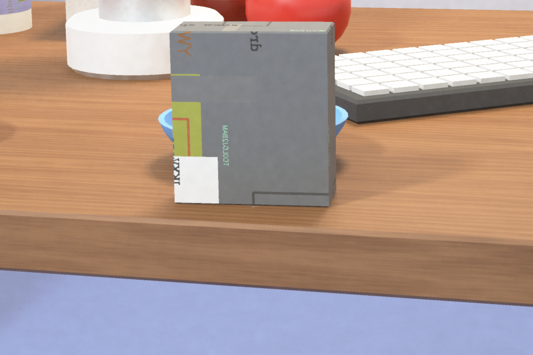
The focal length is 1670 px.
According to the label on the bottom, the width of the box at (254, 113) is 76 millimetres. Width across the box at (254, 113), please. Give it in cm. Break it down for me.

Physical size ≈ 7.6 cm (given)
Answer: 7.6 cm
